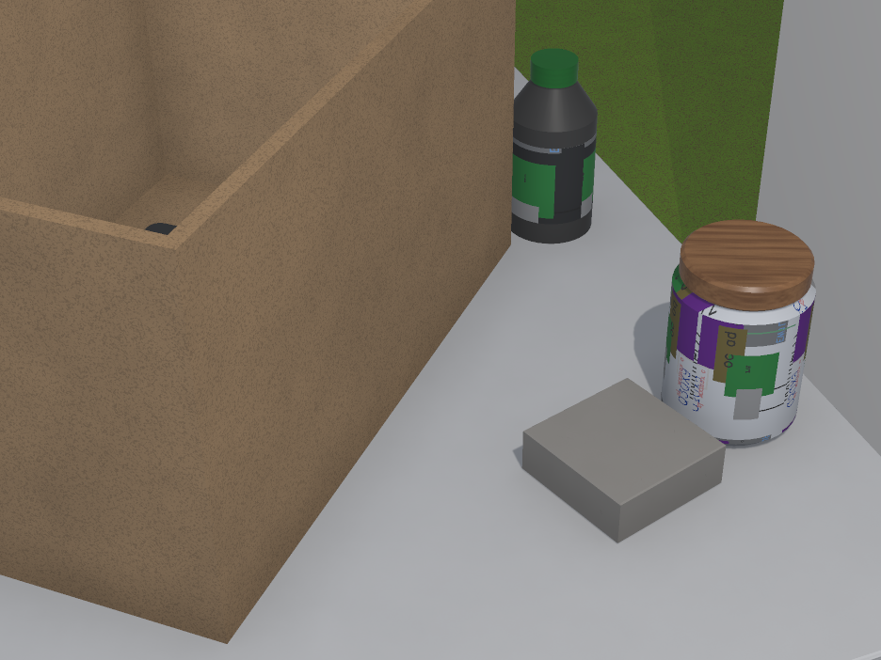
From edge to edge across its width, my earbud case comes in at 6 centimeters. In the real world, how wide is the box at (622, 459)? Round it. 8 centimeters
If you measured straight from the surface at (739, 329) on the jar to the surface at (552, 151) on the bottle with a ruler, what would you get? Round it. 23 centimeters
